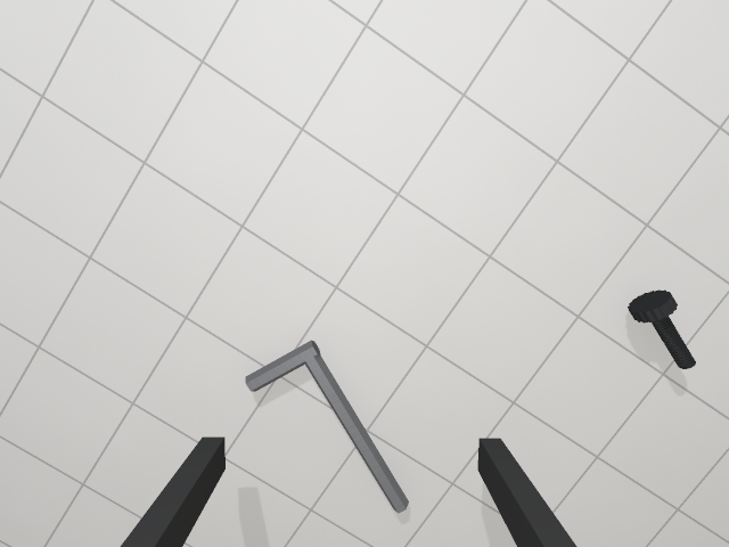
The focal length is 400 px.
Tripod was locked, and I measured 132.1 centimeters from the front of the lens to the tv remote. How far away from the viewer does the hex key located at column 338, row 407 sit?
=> About 15.5 centimeters
